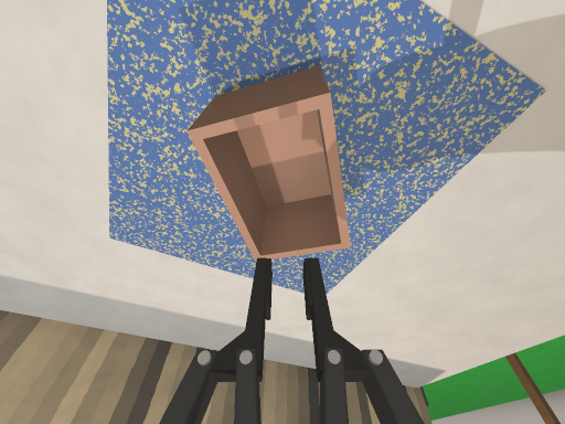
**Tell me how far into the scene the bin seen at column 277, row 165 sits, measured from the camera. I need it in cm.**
Roughly 23.8 centimetres

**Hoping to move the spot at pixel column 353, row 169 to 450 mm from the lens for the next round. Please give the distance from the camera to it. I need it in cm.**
Roughly 24.2 centimetres

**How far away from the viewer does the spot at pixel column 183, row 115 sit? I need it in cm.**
Roughly 21.2 centimetres

